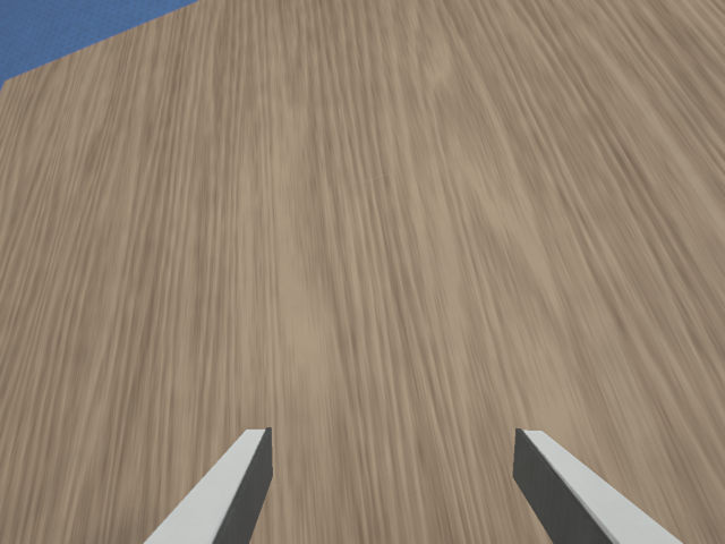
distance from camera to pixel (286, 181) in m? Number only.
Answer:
0.292
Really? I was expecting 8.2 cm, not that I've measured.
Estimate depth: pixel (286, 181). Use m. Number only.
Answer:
0.292
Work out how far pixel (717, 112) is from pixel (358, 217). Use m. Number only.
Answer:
0.242
